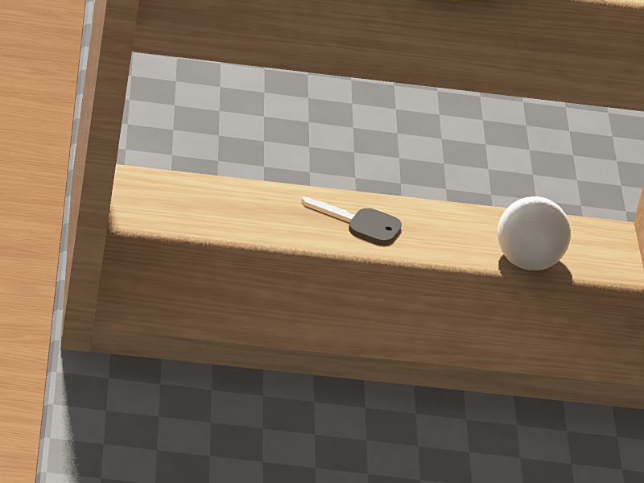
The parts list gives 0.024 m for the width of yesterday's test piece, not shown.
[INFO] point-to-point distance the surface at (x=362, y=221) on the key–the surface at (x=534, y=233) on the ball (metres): 0.1
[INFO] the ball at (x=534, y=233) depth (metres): 1.57
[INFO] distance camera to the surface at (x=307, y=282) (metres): 1.56
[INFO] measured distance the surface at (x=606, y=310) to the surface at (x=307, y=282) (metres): 0.17
